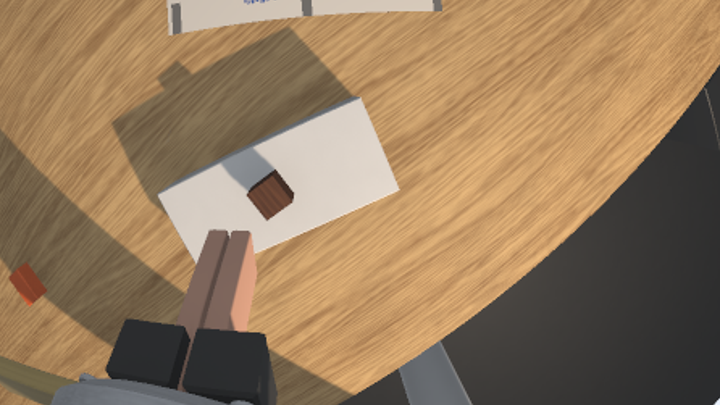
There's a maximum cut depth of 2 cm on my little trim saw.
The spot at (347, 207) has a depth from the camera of 26 cm.
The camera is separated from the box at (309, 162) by 24 cm.
